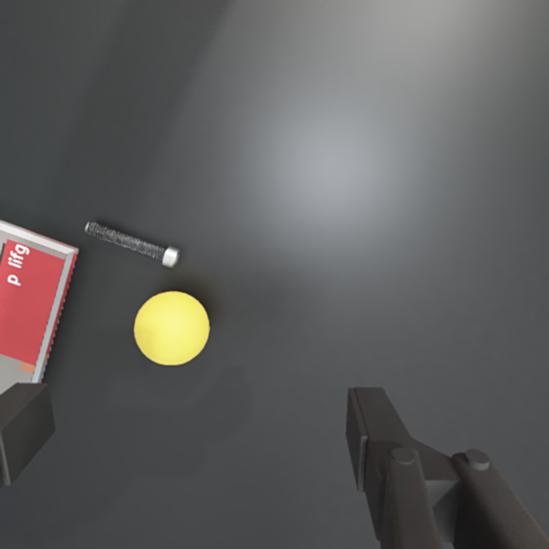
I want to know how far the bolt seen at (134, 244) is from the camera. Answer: 26.1 cm
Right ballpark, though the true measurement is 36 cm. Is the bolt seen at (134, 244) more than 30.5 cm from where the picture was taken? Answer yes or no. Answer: yes
